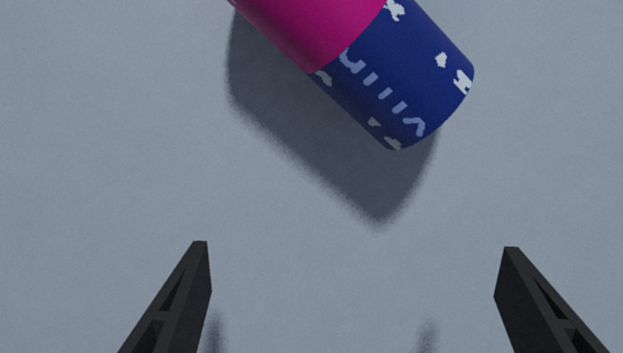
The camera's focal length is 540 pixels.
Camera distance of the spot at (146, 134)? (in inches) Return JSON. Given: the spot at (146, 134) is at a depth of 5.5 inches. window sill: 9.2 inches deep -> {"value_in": 5.5}
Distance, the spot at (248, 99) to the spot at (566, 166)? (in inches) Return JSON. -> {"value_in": 3.5}
